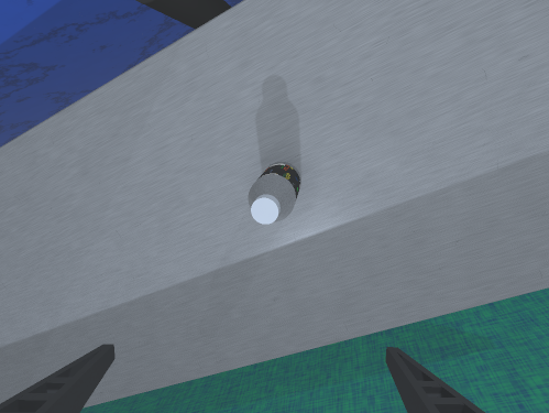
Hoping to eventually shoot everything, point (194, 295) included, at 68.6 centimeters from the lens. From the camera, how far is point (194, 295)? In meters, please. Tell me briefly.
Roughly 0.564 meters from the viewpoint.
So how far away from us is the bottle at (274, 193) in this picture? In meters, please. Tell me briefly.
0.363 meters from the camera.
